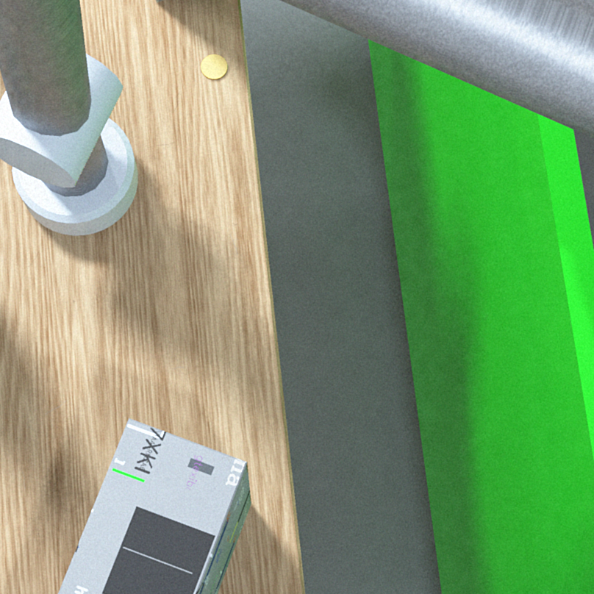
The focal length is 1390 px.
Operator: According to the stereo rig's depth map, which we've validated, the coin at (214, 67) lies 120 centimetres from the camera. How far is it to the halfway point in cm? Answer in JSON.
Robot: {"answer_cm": 60}
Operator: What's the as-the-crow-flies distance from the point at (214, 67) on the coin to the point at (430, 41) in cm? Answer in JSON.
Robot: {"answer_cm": 59.3}
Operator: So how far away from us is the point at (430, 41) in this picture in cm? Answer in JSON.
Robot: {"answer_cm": 62.7}
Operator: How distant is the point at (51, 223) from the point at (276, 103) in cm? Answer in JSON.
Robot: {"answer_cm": 98.6}
